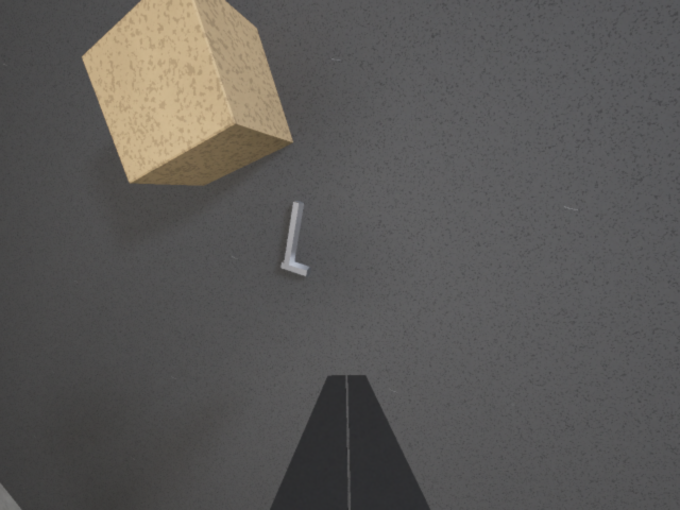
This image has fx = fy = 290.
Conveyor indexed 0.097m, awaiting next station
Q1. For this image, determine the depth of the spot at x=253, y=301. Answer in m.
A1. 0.244

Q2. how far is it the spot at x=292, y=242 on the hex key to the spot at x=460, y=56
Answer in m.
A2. 0.152

